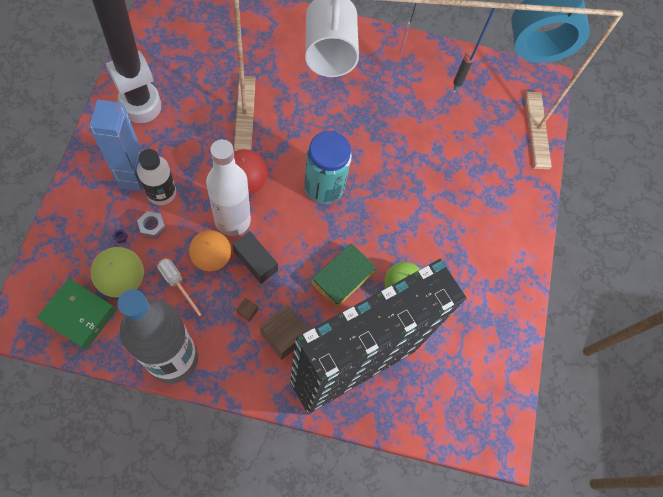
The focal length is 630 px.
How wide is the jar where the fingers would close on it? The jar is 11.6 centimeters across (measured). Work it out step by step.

Real size: about 11.6 cm (from the question)
So the width is 11.6 cm.
